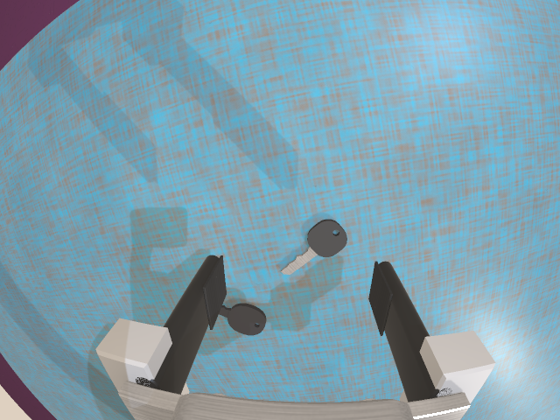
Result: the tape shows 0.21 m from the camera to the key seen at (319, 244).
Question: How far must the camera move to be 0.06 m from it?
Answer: 0.15 m.

